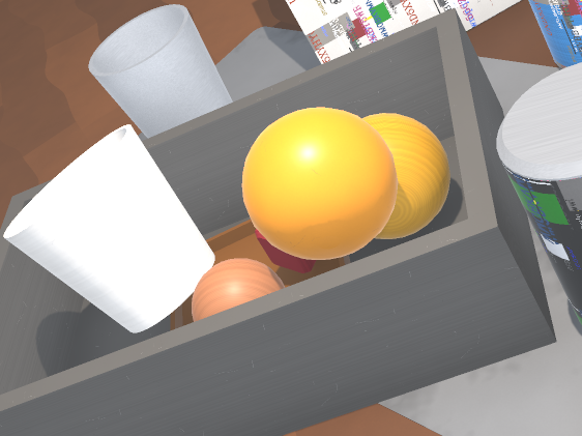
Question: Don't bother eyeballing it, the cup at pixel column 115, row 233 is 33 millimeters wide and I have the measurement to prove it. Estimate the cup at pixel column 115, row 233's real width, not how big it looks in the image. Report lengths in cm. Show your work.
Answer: Real span = 3.3 cm (your figure)
There's nothing to calculate: the width is 3.3 cm.
